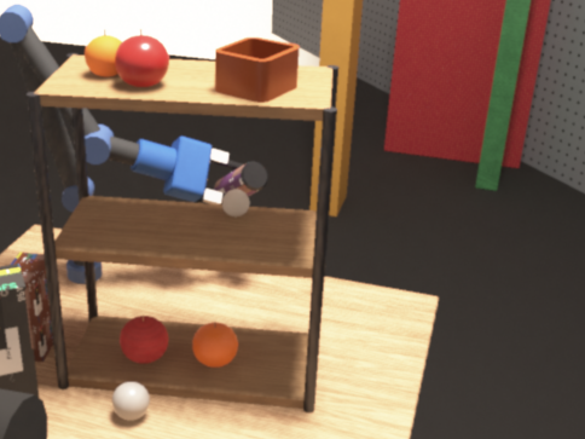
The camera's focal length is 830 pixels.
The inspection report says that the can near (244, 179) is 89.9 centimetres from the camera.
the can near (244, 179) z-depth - 89.9 centimetres
